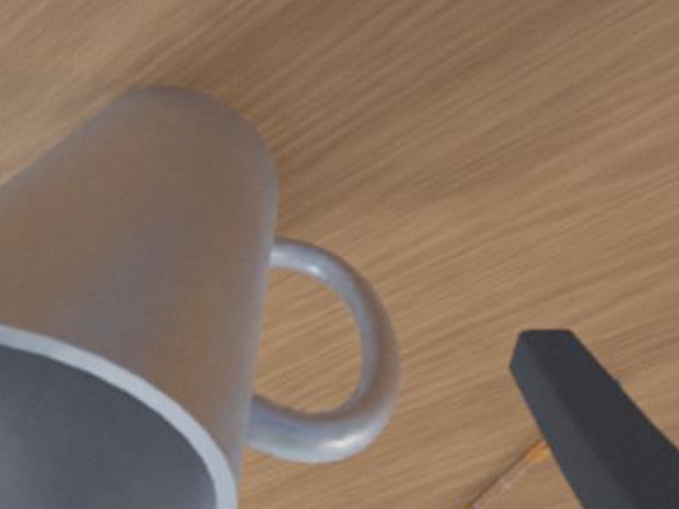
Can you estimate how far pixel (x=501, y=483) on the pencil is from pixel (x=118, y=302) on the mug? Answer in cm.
25.2 centimetres
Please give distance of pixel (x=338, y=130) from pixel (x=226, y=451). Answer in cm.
11.6 centimetres
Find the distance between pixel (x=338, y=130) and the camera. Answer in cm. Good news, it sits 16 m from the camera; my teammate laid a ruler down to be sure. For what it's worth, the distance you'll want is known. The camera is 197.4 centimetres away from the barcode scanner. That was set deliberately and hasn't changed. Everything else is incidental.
It looks closer to 16 centimetres, so I'd double-check that 16 m.
